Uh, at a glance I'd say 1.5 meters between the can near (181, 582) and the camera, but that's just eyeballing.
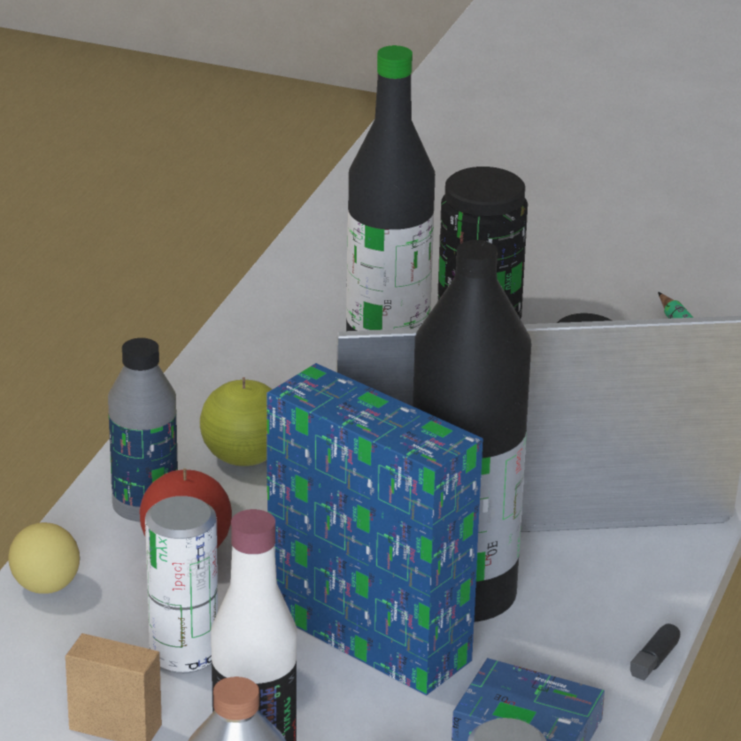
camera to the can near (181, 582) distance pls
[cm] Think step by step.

True size: about 5.3 cm
Opposite edges: (147, 585), (217, 584)
Size in the image = sqrt((217 - 147)^2 + (585 - 584)^2) = 70 px
Focal length: about 2710 px
Depth = focal length * true size / size in the image = 2710 * 5.3 / 70 = 205.2 cm
